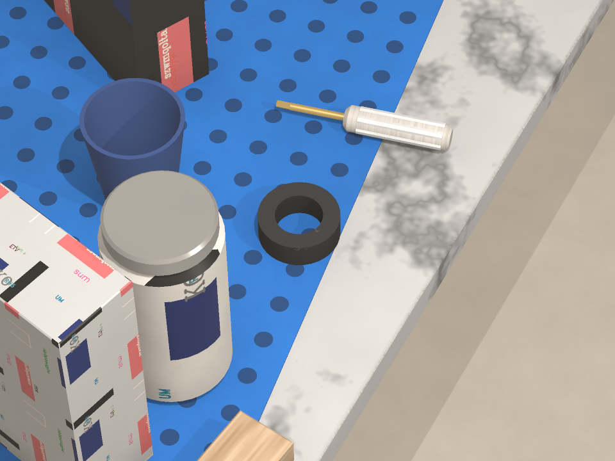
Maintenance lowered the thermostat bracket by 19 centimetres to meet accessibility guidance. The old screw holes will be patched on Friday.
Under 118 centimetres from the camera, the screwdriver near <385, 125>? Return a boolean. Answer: False
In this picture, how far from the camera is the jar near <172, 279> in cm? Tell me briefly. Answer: The camera sees the jar near <172, 279> at a depth of 134 centimetres.
